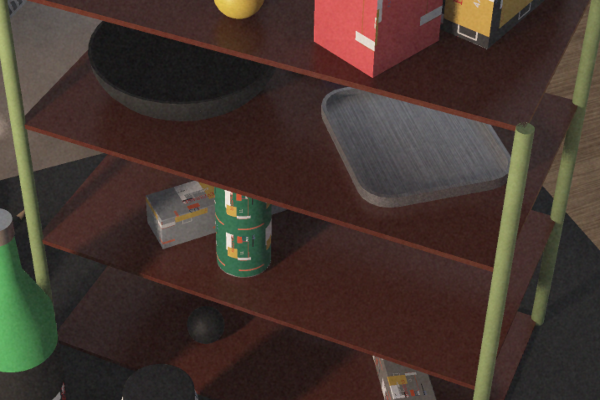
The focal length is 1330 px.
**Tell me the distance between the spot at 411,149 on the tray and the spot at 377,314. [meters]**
0.163 m

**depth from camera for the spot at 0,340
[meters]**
1.158 m

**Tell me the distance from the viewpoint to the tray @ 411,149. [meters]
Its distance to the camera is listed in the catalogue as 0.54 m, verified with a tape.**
0.54 m

